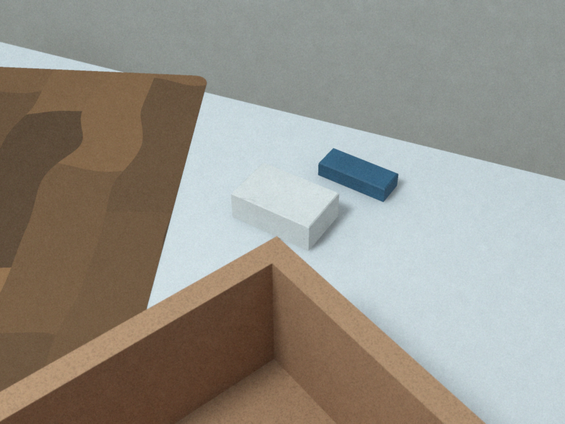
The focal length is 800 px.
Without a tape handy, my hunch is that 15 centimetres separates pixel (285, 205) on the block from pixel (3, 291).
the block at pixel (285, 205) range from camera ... 47 centimetres
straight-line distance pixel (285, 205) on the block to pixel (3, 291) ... 17 centimetres
